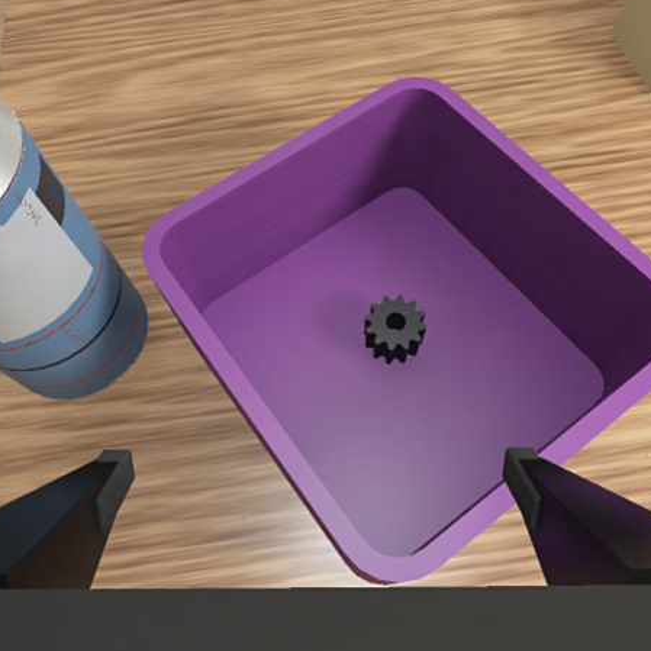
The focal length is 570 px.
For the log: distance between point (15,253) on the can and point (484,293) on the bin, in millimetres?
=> Approximately 194 mm.
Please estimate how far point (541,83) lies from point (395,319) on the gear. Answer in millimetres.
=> Approximately 180 mm.
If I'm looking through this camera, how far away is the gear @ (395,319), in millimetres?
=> Approximately 252 mm.
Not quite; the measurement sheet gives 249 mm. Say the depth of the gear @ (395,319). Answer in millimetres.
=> 249 mm.
